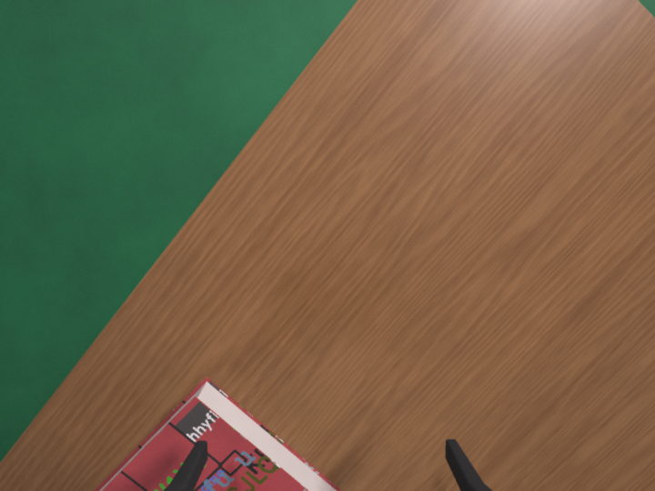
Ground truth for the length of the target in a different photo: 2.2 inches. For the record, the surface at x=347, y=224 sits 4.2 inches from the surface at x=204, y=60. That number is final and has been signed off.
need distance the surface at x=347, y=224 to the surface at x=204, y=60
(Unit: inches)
4.2 inches
